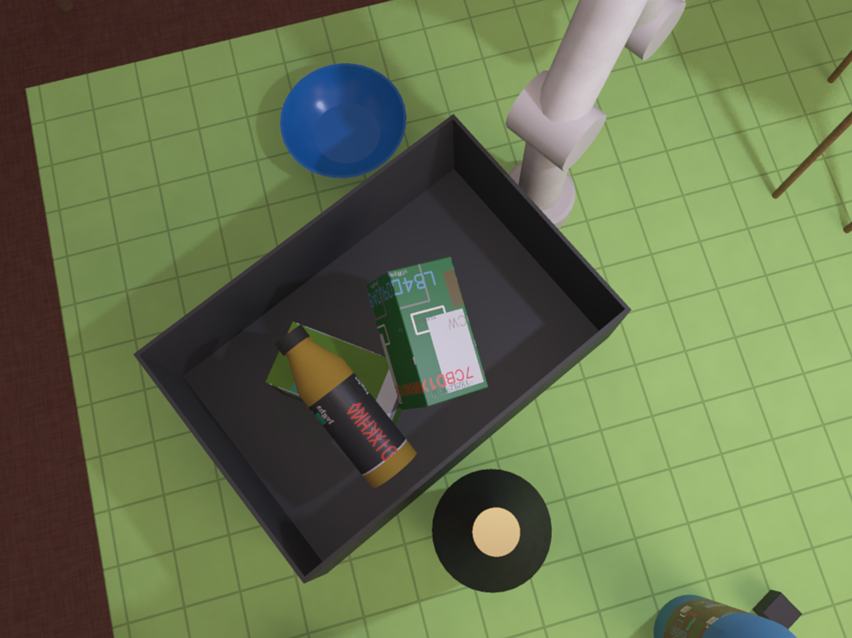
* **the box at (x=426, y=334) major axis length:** 12.3 cm
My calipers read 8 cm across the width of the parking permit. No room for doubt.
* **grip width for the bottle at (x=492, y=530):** 8.5 cm
